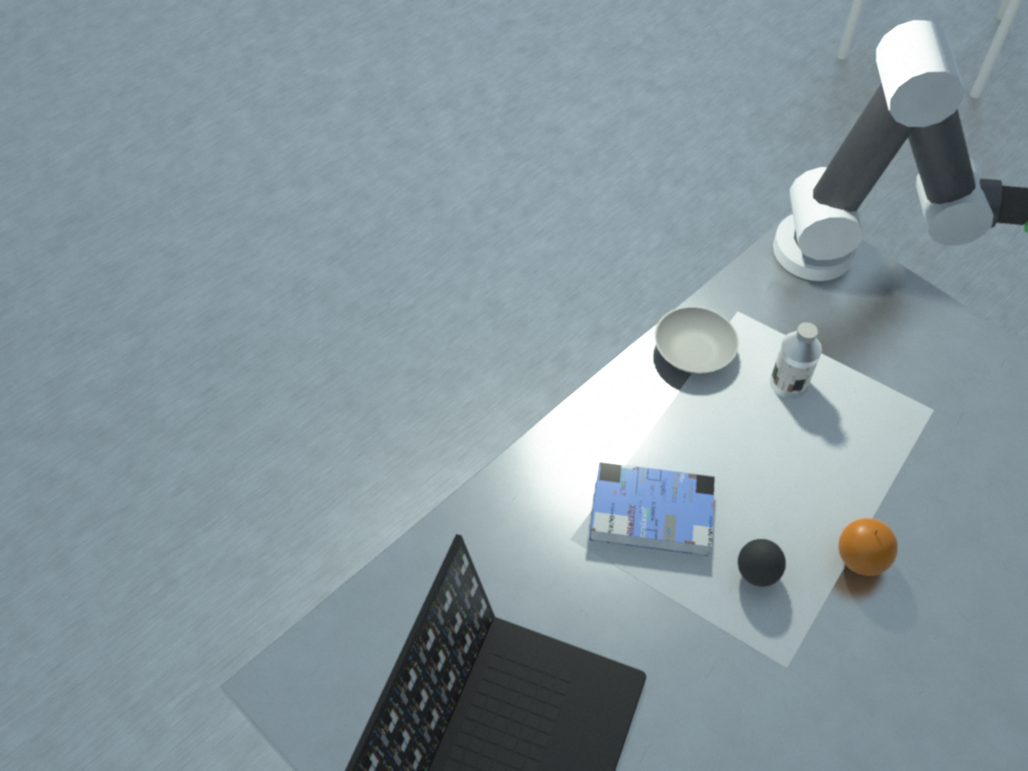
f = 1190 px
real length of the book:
0.17 meters
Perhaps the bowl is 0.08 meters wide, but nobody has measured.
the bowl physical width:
0.13 meters
